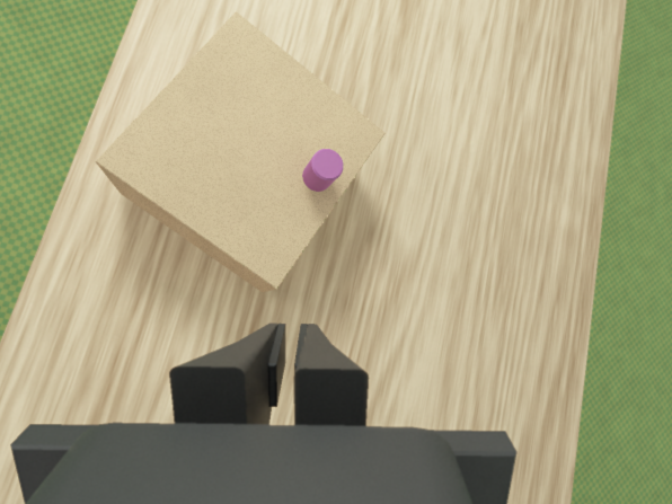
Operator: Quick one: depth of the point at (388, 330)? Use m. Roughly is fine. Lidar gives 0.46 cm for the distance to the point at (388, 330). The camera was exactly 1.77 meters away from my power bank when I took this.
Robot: About 0.46 meters, going by the photo. Is 0.46 cm a typo?
